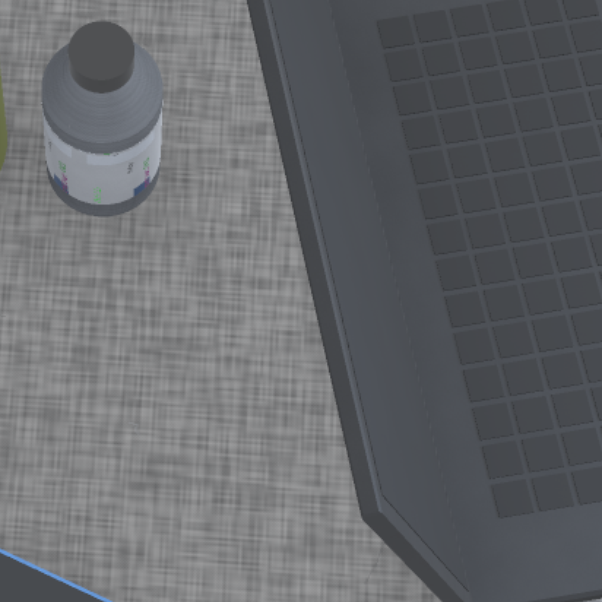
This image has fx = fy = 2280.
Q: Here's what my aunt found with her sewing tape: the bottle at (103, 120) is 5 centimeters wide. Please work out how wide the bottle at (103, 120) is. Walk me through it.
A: Physical size = 5.0 cm, as given
So the width is 5.0 cm.
